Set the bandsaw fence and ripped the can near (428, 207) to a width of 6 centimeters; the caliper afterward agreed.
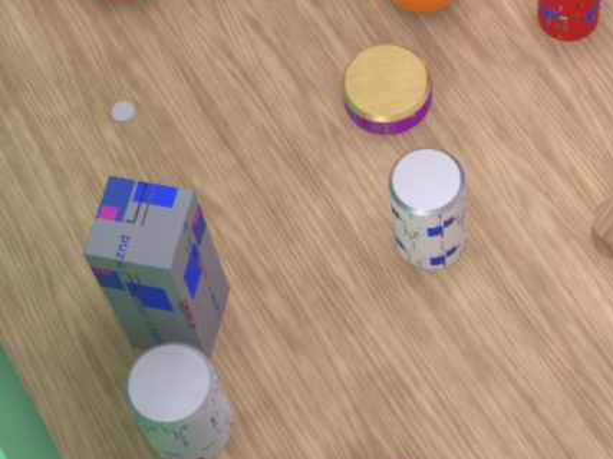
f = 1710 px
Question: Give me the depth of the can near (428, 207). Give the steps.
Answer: Real size = 6.0 cm (from the question)
Edges: (391, 211), (466, 205)
Apparent size = √((466 - 391)² + (211 - 205)²) = 75 px
Depth = focal length × real size / apparent size = 1710 × 6.0 / 75 = 136.8 cm
